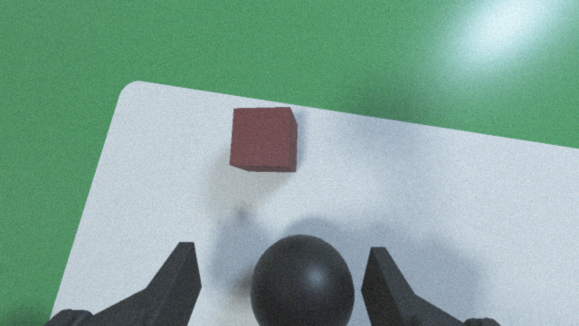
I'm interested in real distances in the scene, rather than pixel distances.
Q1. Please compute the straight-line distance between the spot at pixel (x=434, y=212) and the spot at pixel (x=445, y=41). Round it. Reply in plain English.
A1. From the spot at pixel (x=434, y=212) to the spot at pixel (x=445, y=41) it is 0.08 m.

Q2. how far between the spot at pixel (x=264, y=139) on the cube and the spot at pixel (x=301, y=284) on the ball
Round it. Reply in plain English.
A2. The Euclidean distance from the spot at pixel (x=264, y=139) on the cube to the spot at pixel (x=301, y=284) on the ball measures 0.06 m.

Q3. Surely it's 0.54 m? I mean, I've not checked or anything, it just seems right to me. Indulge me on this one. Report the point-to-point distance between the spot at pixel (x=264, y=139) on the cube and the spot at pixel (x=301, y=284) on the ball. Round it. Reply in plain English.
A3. The 3D distance between the spot at pixel (x=264, y=139) on the cube and the spot at pixel (x=301, y=284) on the ball comes to 0.06 m.

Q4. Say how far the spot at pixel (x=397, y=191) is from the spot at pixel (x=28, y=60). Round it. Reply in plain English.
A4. The spot at pixel (x=397, y=191) and the spot at pixel (x=28, y=60) are 0.25 m apart.

